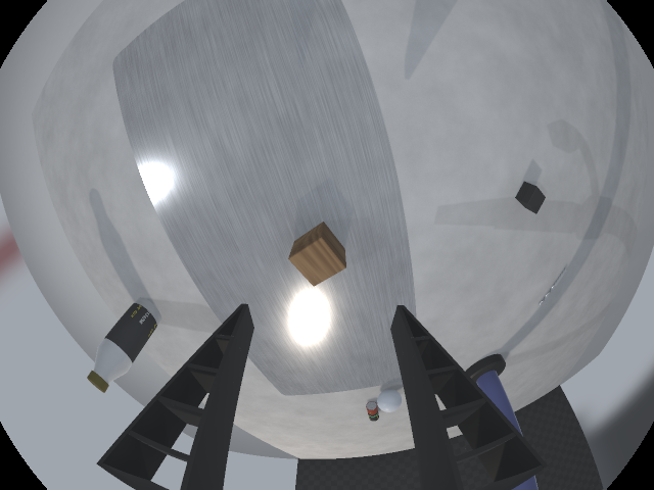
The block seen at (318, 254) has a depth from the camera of 18.1cm.
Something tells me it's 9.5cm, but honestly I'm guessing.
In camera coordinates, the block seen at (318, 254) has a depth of 18.1cm.
